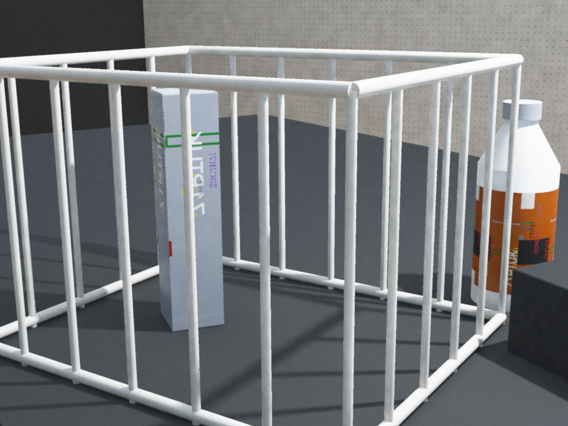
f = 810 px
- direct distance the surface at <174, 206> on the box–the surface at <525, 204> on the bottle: 27 cm
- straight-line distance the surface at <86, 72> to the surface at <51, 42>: 379.5 cm
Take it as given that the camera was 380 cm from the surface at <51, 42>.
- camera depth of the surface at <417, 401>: 46 cm
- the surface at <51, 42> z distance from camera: 380 cm
